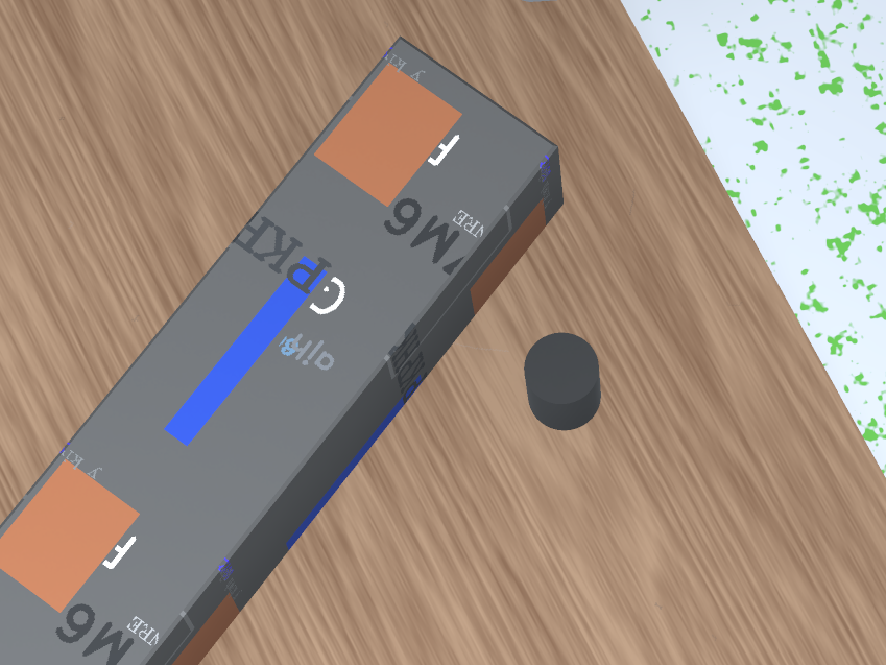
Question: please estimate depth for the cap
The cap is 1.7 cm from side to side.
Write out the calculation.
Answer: True span ≈ 1.7 cm (as stated)
Edges: (526, 384), (599, 378)
Span in pixels = √((599 - 526)² + (384 - 378)²) = 73 px
Focal length ≈ 3530 px
Depth = focal length · true span / span in pixels = 3530 · 1.7 / 73 = 82.2 cm
